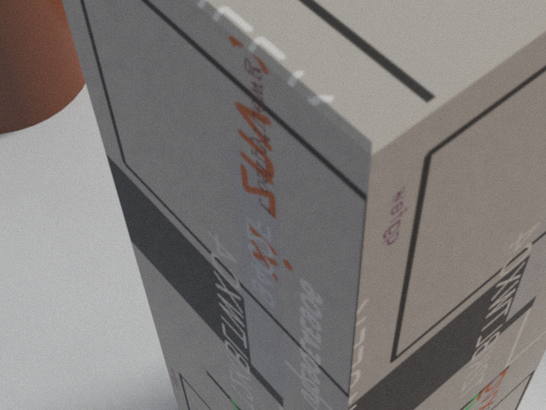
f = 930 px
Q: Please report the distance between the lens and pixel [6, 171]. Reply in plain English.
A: It's roughly 349 mm from the lens.
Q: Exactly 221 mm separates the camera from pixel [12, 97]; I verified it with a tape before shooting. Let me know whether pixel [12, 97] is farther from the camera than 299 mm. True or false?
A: False.
